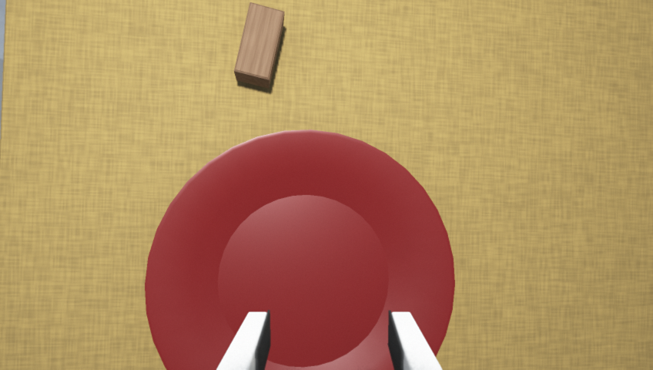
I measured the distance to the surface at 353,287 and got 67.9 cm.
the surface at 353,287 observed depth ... 67.9 cm
